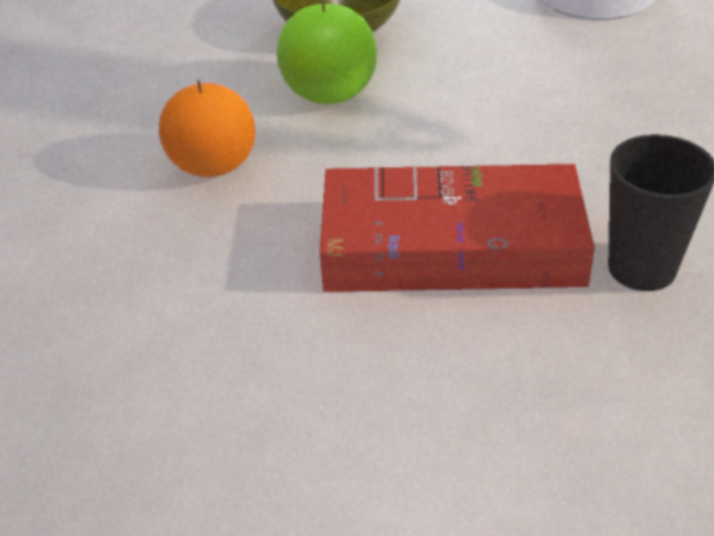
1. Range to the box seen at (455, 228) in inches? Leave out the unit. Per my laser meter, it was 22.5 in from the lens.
22.5
